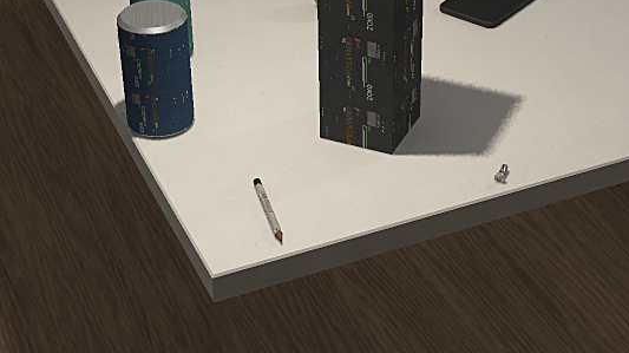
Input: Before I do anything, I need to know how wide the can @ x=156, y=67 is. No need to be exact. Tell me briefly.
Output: Somewhere near 6 cm.
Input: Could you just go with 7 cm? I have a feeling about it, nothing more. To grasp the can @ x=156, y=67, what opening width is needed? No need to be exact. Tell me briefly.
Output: I'd say 6 cm.
